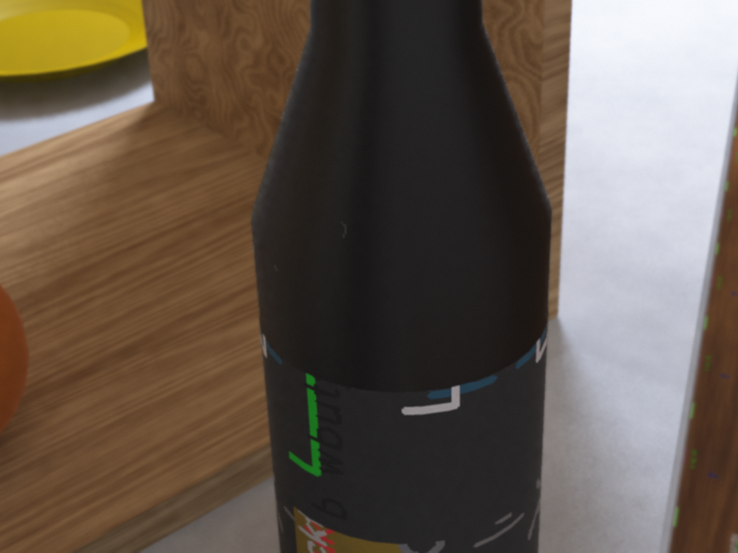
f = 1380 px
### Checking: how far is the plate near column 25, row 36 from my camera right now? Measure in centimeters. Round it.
73 centimetres

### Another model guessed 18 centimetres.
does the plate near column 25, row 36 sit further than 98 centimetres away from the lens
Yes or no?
no

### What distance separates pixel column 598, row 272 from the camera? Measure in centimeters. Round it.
52 centimetres

